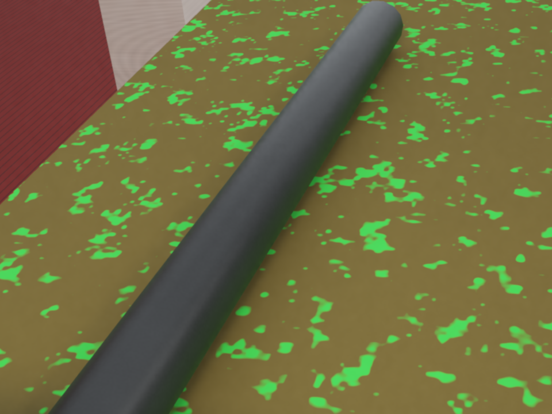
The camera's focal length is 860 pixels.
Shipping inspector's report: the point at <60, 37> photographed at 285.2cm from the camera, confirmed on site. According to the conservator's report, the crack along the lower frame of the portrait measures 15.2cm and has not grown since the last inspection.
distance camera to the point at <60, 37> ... 285.2cm
